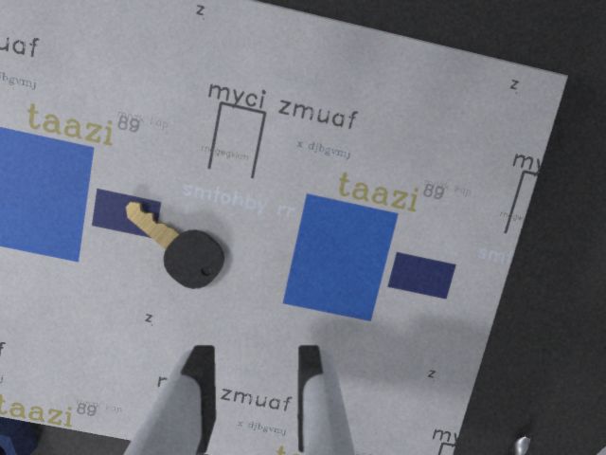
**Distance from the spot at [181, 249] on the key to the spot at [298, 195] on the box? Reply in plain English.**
Around 2 in, point to point.

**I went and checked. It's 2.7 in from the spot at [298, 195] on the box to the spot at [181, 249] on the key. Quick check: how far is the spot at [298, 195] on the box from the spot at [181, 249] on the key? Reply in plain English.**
No need to estimate: it's 2.7 in.

